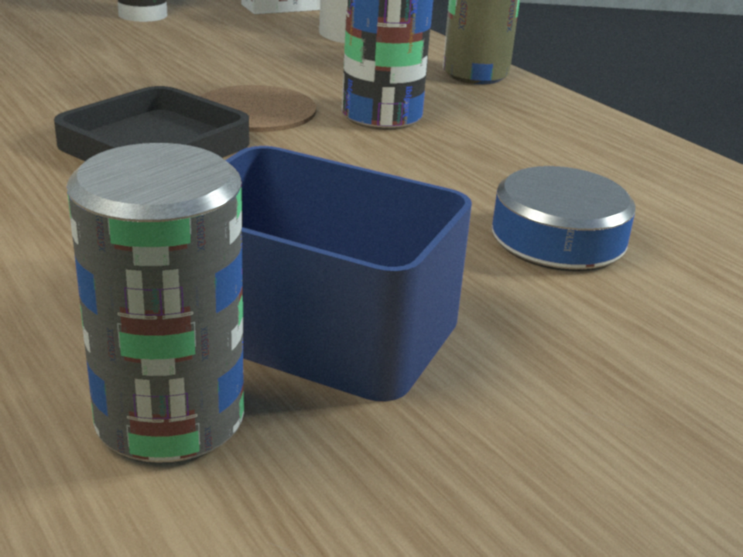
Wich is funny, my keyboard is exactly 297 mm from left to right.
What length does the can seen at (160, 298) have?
132 mm

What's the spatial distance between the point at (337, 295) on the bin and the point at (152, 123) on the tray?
357 mm

